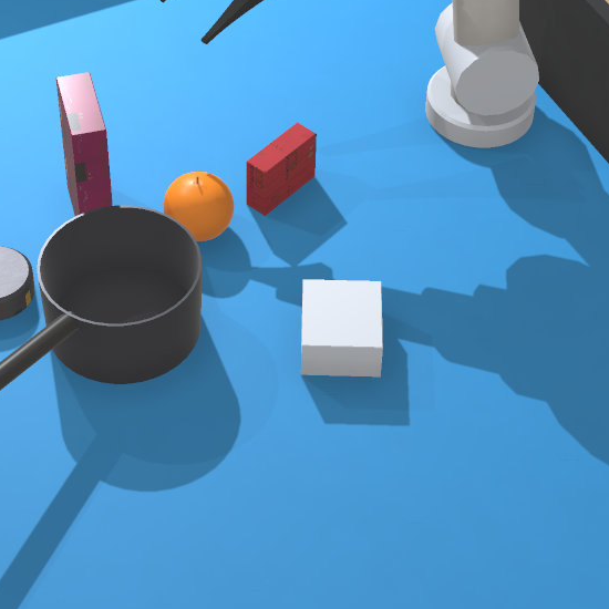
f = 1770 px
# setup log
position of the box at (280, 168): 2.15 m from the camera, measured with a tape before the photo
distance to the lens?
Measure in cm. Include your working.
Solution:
Depth ≈ 215.0 cm (given)
No estimate is needed, so the answer is 215.0 cm.
